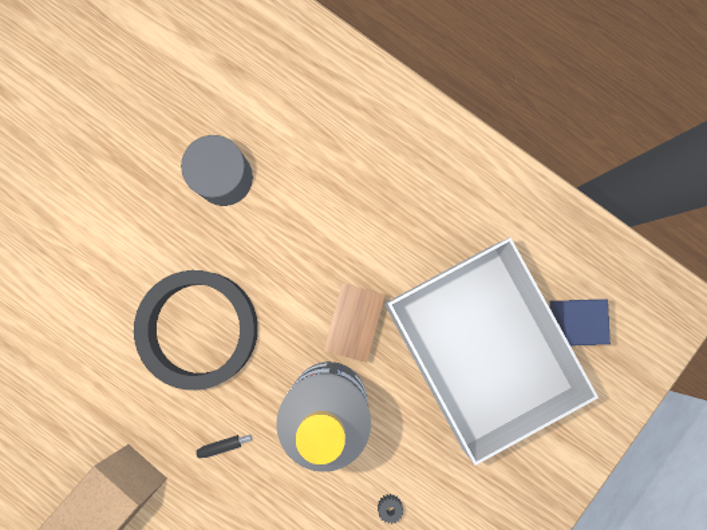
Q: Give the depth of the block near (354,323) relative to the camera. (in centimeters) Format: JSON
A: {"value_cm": 52.8}
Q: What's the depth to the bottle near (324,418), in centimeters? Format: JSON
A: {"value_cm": 38.7}
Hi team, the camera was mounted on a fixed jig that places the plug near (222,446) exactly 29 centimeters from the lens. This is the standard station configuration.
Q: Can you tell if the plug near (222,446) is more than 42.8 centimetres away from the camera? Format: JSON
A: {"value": false}
